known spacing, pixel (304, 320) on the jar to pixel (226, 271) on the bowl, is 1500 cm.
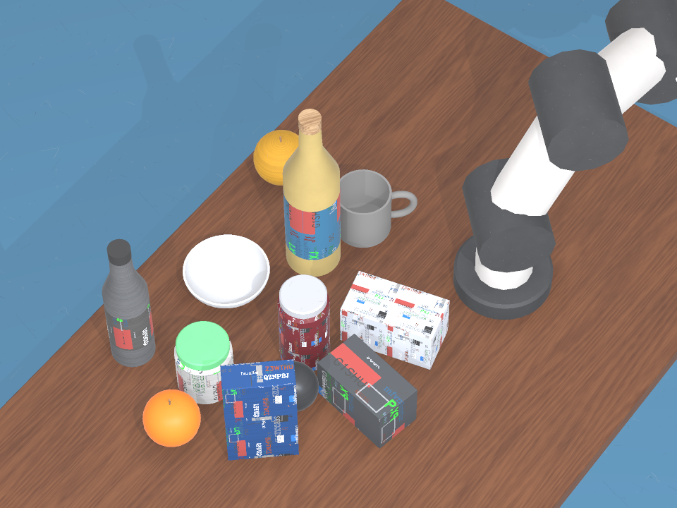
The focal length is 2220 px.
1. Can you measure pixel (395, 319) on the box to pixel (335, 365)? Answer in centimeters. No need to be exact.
11 cm.
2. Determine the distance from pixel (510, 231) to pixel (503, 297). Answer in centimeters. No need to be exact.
16 cm.
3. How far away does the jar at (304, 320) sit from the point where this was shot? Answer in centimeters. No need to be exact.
288 cm.
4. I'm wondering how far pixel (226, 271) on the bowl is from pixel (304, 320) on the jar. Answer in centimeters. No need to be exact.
1500 cm can't be right. It looks like about 23 cm.
